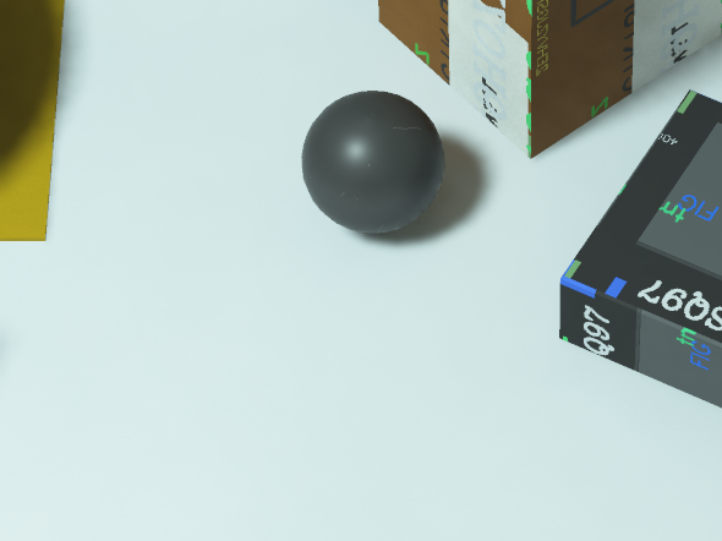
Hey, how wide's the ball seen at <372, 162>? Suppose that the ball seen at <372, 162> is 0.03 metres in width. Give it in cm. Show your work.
True size = 3.0 cm (from the question)
Answer: 3.0 cm
